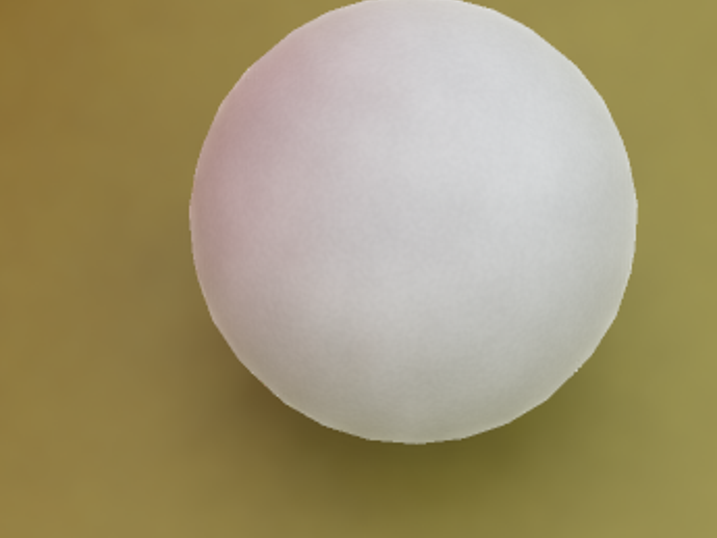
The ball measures 2.6 inches across.
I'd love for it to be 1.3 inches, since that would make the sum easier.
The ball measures 2.6 inches across.
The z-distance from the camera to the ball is 12.2 inches.
